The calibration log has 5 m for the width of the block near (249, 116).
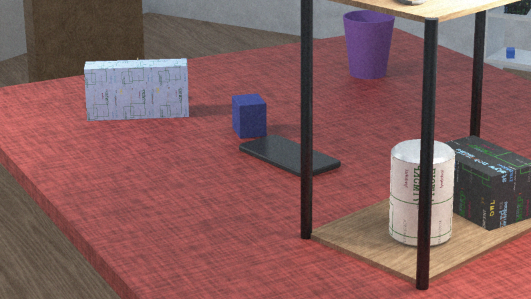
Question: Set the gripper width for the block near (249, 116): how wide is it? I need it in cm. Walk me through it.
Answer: 5 m can't be right, so I'll go by the picture.
Distance from the camera: about 170.8 cm
Edges: (232, 116), (266, 116)
Size in the image = 266 - 232 = 34 px
Focal length: about 1150 px
Physical size = distance from the camera * size in the image / focal length = 170.8 * 34 / 1150 = 5.0 cm
